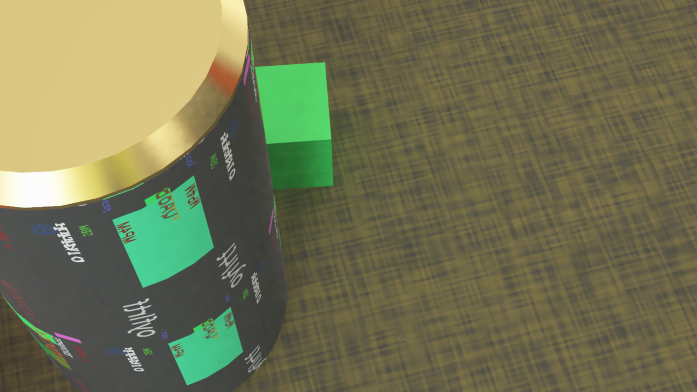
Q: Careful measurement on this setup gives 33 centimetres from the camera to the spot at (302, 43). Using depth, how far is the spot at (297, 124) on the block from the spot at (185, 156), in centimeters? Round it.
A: 11
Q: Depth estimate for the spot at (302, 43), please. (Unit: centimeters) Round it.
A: 33
